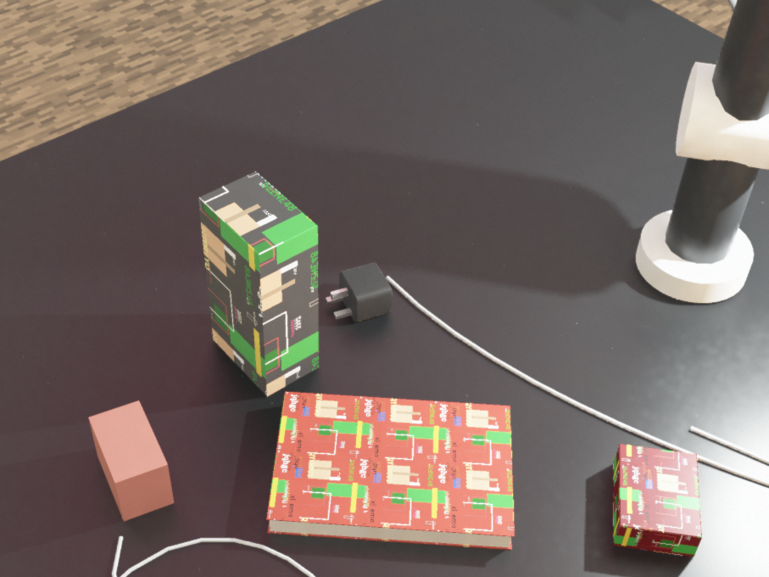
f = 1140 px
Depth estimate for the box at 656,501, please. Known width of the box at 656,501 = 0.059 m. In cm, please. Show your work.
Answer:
Actual size: about 5.9 cm (given)
Edges: (613, 500), (699, 500)
Size in pixels = 699 - 613 = 86 px
Distance = focal length * actual size / size in pixels = 1140 * 5.9 / 86 = 78.2 cm
